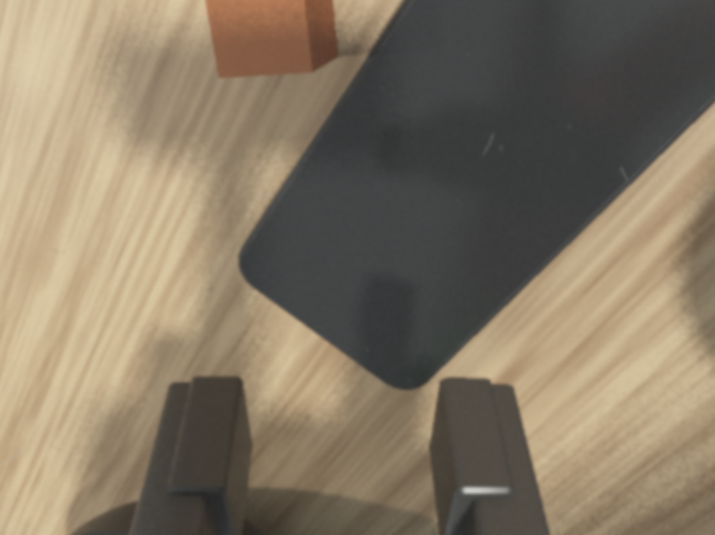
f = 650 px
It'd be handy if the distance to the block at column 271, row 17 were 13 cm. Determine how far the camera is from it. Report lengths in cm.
roughly 14 cm
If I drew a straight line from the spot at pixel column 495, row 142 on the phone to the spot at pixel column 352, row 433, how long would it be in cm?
roughly 11 cm
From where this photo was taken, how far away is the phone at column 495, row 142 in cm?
roughly 16 cm
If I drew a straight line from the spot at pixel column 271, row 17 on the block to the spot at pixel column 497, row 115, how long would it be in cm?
roughly 6 cm
